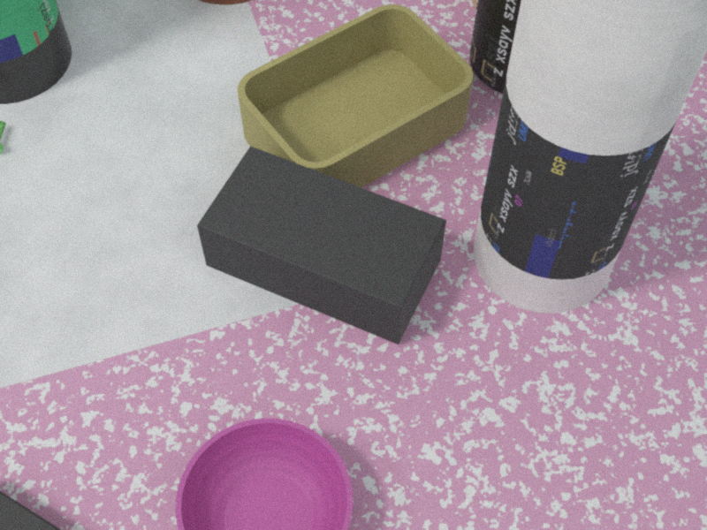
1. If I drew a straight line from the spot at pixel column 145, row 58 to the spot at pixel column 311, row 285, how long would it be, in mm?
Close to 249 mm.
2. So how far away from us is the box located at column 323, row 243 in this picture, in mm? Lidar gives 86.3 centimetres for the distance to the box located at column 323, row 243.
The camera is 863 mm from the box located at column 323, row 243.
